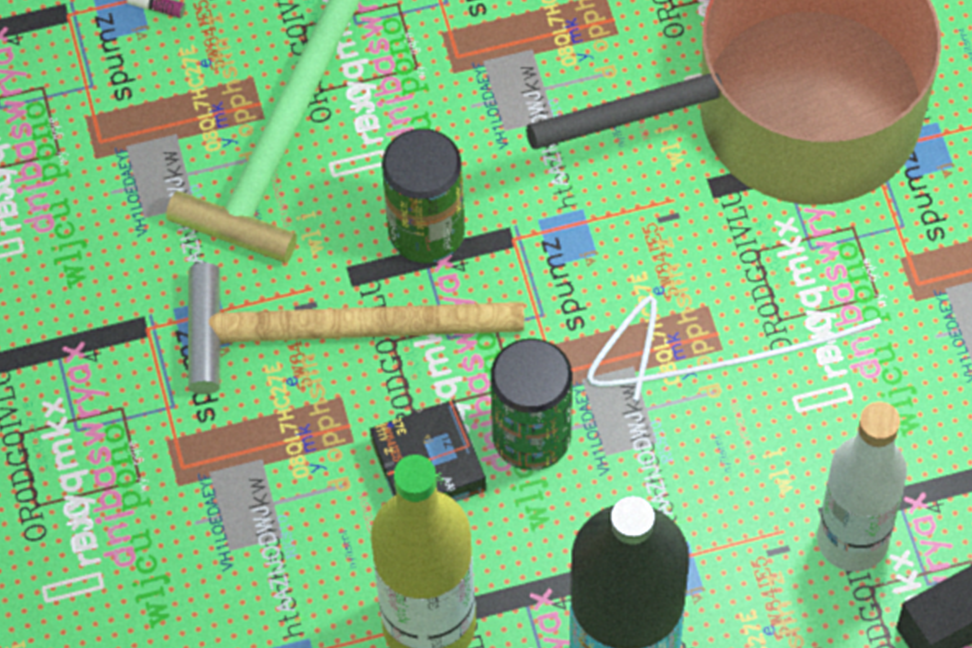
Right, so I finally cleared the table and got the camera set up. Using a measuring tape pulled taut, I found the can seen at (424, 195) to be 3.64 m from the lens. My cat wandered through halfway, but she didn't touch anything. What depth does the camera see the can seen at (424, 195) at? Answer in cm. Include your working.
Distance from the camera = 364.0 cm (from the question)
So the depth is 364.0 cm.
